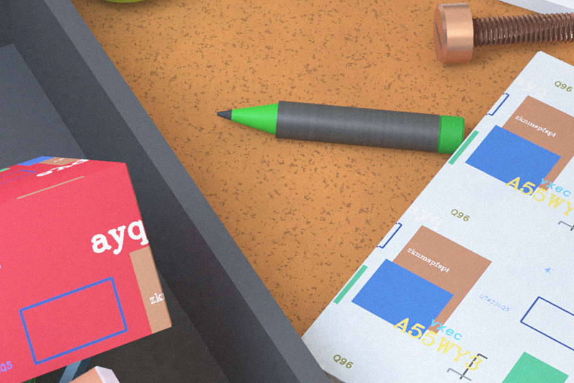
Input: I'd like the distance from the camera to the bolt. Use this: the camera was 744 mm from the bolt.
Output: 744 mm
